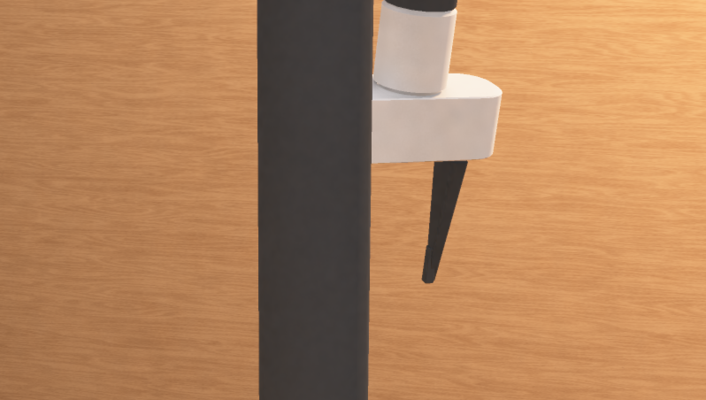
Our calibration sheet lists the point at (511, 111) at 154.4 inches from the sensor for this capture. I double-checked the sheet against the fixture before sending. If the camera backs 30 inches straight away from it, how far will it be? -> 184.4 inches.
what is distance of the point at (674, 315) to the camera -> Roughly 152.7 inches.
